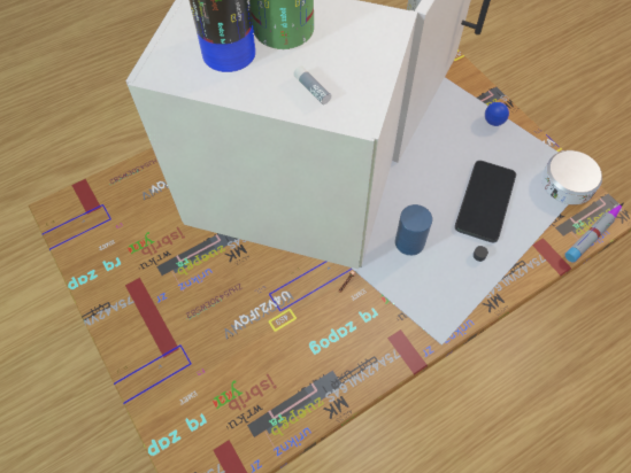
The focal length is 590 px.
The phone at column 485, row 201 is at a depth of 90.9 cm.
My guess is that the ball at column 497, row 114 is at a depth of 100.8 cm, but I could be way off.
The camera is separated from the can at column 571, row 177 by 89.7 cm.
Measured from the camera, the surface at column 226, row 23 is 59.6 cm away.
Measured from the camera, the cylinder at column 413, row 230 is 81.2 cm away.
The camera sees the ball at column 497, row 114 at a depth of 96 cm.
